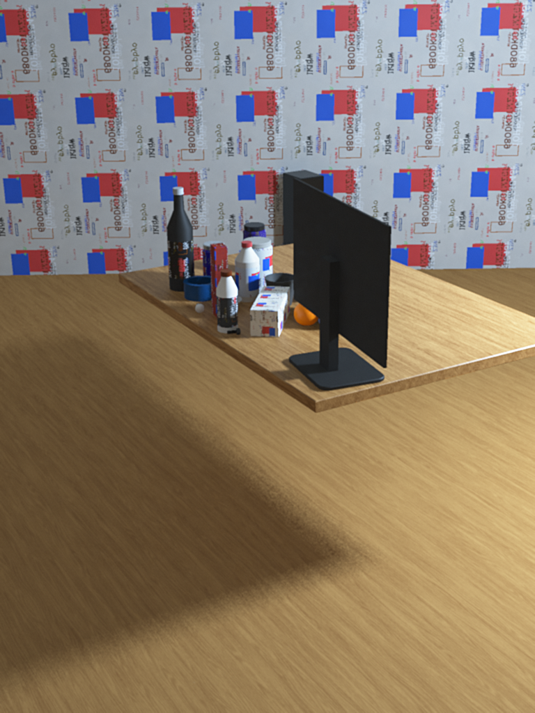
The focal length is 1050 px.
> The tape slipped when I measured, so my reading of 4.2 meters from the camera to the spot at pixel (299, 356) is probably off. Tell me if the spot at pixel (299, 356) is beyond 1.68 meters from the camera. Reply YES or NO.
YES
